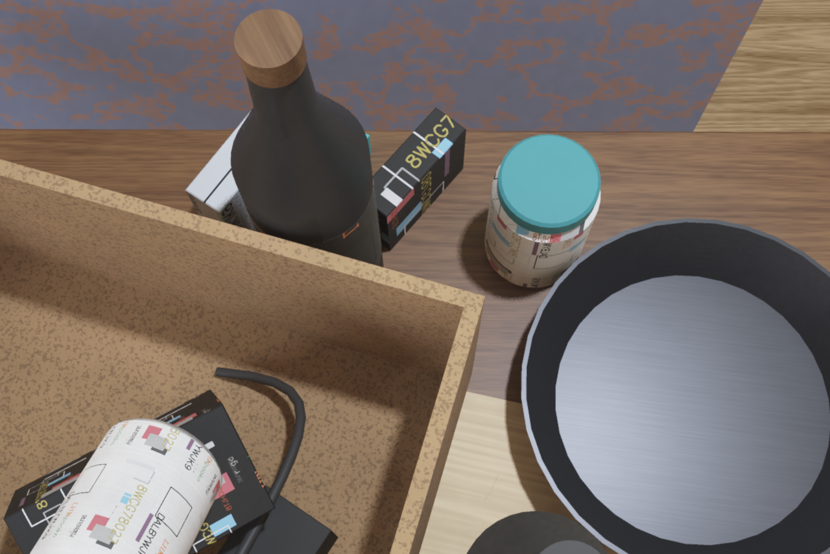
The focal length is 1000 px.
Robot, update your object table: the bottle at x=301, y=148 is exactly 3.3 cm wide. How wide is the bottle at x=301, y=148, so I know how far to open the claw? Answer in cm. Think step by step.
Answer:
Real span ~ 3.3 cm (as stated)
So the width is 3.3 cm.
